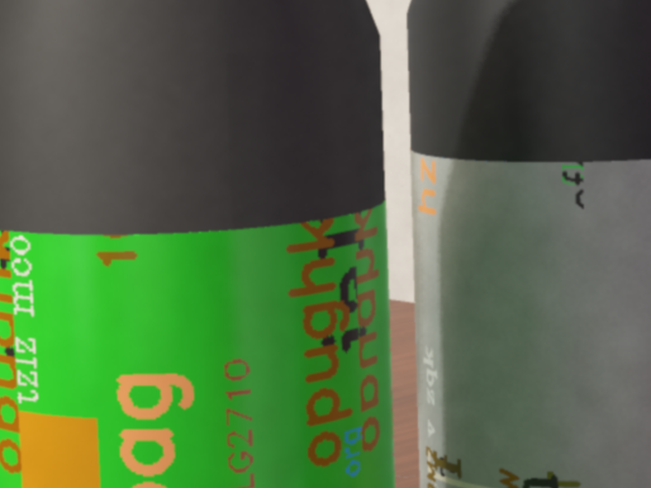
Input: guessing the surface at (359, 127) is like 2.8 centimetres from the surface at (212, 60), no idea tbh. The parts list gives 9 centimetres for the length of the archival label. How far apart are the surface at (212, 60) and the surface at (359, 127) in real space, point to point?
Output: 2.6 centimetres
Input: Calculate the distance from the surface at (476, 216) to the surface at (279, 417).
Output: 8 centimetres
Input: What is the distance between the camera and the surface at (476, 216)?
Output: 36.4 centimetres
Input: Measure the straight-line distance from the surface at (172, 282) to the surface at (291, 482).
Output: 3.2 centimetres
